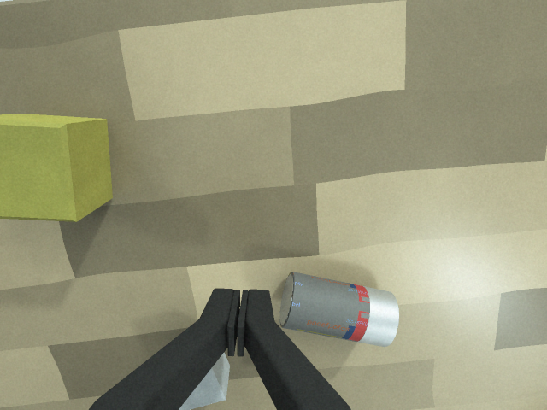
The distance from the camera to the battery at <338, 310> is 15.2 centimetres.
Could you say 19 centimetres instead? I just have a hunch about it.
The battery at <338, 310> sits 15.2 centimetres from the camera.
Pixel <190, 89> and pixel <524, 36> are 14.2 centimetres apart.
